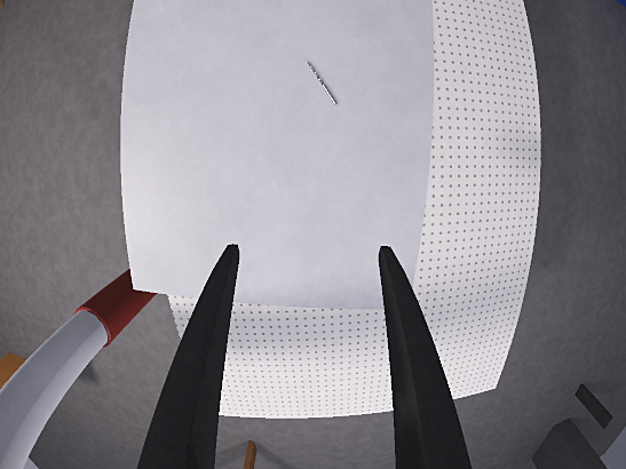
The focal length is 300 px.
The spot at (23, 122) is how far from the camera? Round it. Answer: 38 in
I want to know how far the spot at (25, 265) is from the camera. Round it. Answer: 47 in
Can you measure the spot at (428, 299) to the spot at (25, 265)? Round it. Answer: 79 in
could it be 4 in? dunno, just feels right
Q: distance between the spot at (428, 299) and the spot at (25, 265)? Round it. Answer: 79 in
